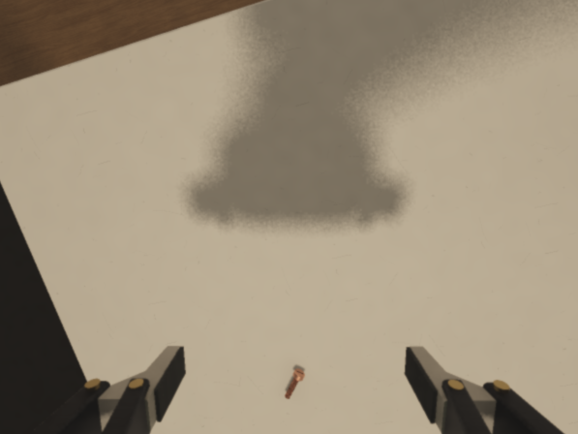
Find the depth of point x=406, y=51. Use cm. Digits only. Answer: 21.2
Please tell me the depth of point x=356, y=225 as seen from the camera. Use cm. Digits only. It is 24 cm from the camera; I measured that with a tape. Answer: 24
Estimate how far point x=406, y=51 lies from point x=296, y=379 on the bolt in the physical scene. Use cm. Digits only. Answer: 26.8
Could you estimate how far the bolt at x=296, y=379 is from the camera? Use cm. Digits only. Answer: 25.6
